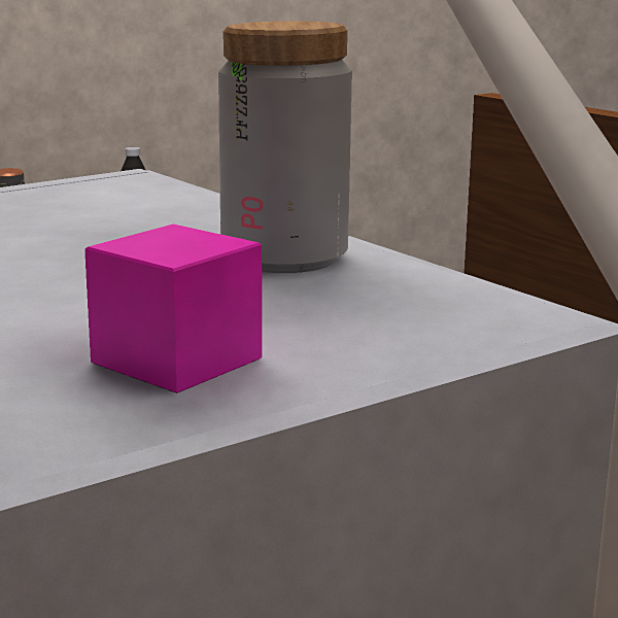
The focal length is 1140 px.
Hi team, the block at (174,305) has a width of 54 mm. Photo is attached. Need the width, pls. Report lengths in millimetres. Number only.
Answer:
54
